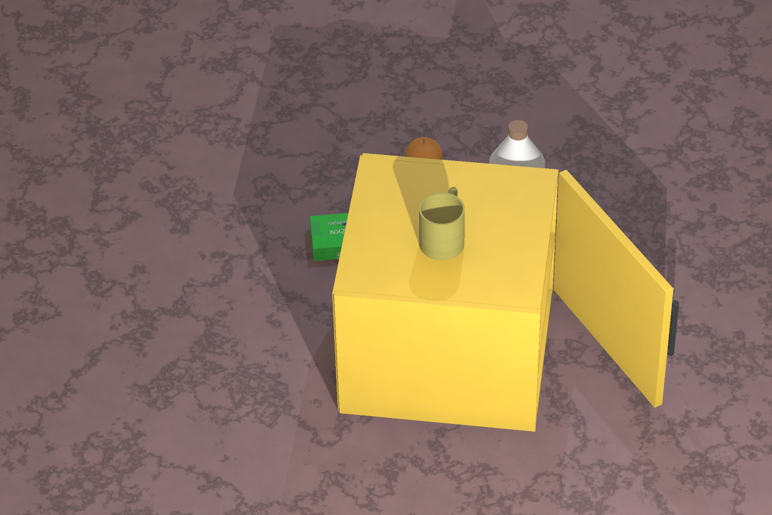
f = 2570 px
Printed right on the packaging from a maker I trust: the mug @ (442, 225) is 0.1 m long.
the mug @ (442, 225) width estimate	0.07 m
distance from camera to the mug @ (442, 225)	3.75 m
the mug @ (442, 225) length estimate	0.1 m
